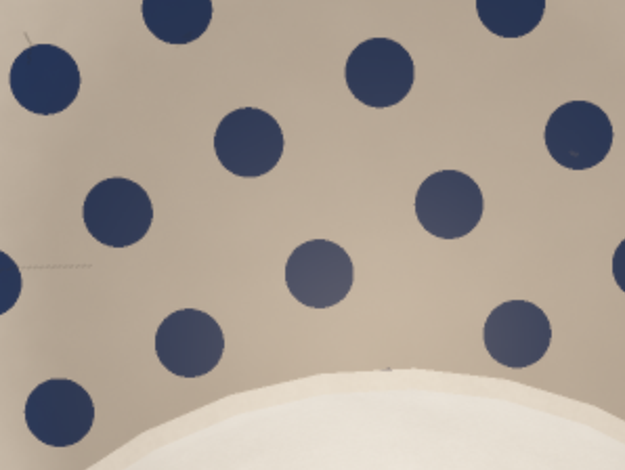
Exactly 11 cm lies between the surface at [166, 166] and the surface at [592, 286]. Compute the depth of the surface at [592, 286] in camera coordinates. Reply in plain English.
23.2 cm from the camera.

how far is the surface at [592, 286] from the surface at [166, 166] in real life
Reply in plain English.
No need to estimate: it's 11 cm.

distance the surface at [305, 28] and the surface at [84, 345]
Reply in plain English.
I get 9.5 cm.

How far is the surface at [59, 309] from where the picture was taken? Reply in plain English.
23.9 cm.

